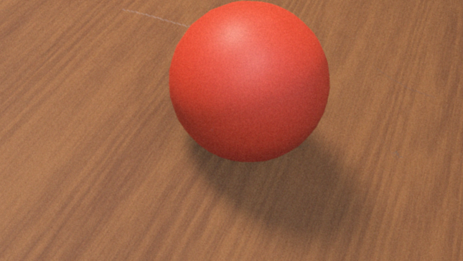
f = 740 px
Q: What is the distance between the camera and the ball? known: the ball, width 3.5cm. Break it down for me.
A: Physical size = 3.5 cm (your figure)
Opposite edges: (192, 24), (305, 138)
Size in pixels = √((305 − 192)² + (138 − 24)²) = 161 px
Depth = focal length × physical size ÷ size in pixels = 740 × 3.5 ÷ 161 = 16.1 cm
